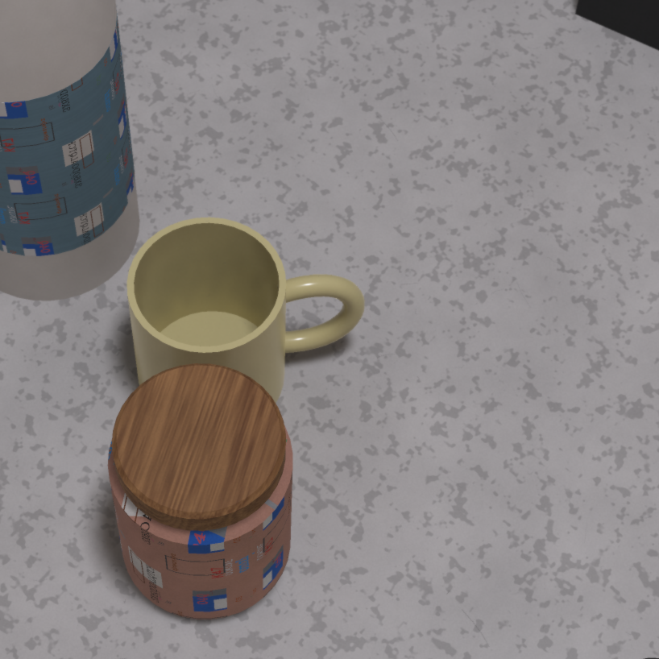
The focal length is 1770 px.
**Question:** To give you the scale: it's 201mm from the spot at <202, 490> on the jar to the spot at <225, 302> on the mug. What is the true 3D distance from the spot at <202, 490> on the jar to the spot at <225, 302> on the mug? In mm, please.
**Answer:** 201mm

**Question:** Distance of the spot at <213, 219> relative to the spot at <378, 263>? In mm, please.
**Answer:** around 137mm

